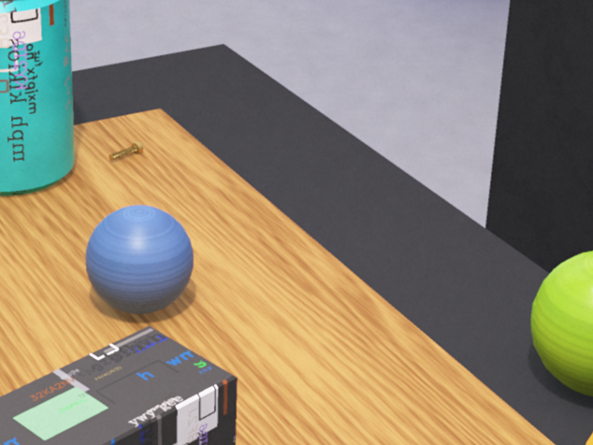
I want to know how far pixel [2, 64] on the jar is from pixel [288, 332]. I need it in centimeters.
It comes to 23.4 centimetres.
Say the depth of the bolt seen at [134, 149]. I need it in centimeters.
97.8 centimetres, roughly.
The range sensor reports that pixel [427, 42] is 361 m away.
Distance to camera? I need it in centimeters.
361 m can't be right. It looks like about 361 centimetres.
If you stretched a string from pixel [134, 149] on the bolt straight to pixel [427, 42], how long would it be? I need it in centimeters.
It comes to 268.9 centimetres.
